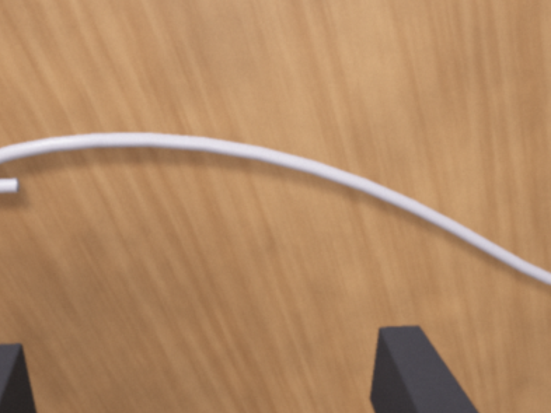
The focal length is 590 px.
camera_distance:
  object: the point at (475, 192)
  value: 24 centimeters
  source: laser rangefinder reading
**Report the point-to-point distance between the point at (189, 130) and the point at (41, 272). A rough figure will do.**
Straight line: 8 centimeters.

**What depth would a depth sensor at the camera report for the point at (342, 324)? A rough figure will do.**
26 centimeters.

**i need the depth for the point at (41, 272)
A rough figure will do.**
The camera is 22 centimeters from the point at (41, 272).

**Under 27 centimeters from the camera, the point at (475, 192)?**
yes

